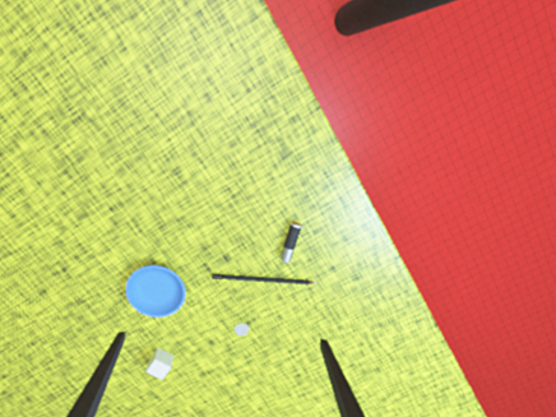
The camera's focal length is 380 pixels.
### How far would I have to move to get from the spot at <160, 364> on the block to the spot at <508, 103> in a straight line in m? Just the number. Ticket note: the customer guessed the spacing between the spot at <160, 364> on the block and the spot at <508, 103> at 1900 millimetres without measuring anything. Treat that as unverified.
1.373

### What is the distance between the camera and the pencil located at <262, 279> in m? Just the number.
0.49

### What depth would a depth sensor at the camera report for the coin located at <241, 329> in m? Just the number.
0.517

